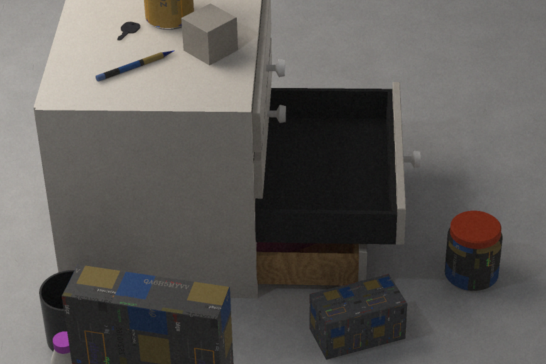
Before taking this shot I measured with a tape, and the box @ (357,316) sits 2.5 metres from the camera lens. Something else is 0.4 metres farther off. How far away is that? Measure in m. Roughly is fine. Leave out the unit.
2.9
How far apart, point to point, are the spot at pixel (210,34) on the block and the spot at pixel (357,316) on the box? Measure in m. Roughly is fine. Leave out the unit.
0.6
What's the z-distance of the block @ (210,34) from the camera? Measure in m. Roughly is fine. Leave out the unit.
2.5
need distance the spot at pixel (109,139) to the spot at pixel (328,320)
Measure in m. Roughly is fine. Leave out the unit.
0.5
